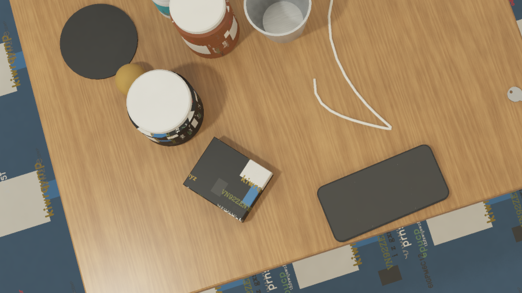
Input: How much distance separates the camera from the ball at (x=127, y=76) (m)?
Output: Roughly 1.5 meters from the viewpoint.
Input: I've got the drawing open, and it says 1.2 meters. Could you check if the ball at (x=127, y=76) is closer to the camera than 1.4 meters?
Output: Yes
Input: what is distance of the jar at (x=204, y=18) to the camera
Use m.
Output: Depth: 1.1 meters.
